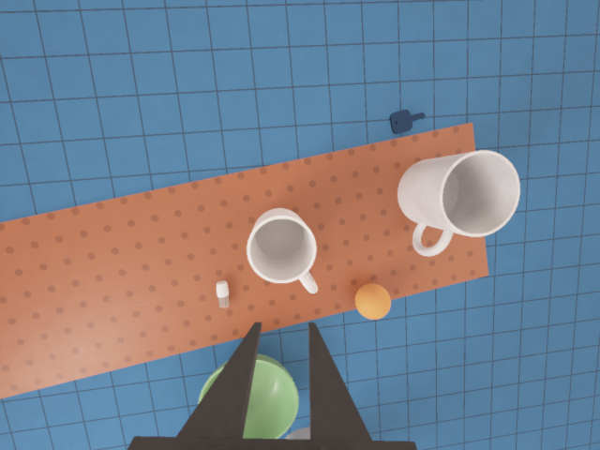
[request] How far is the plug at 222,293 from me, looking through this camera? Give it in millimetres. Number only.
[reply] 347
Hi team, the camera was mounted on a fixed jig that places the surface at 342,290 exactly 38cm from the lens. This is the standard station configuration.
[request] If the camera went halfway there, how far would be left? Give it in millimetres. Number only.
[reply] 190
